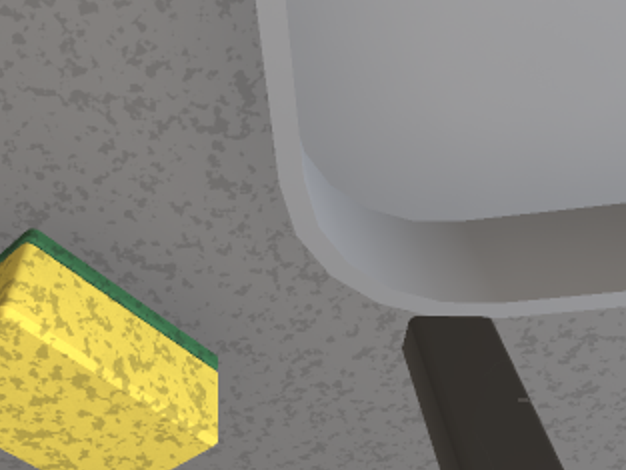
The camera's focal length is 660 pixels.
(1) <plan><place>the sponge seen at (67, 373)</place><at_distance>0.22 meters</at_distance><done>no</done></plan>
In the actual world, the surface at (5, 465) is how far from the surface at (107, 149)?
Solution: ~0.171 meters.
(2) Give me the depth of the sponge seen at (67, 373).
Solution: ~0.186 meters.
